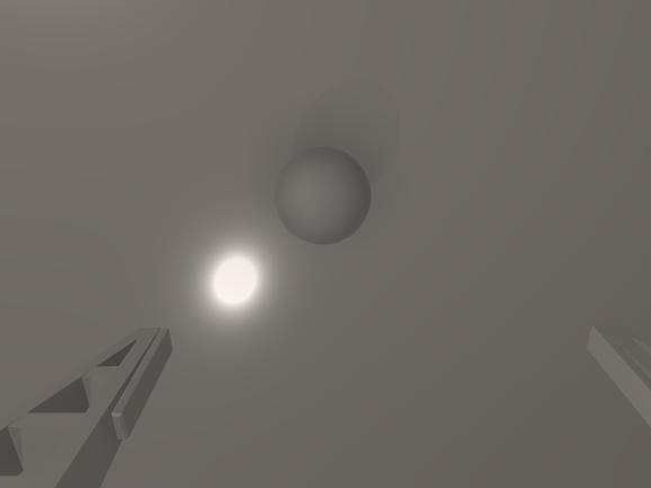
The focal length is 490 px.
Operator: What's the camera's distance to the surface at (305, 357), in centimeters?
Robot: 43.3 cm
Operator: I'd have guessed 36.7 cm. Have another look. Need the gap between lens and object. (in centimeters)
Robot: 43.3 cm
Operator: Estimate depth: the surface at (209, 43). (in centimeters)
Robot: 32.9 cm
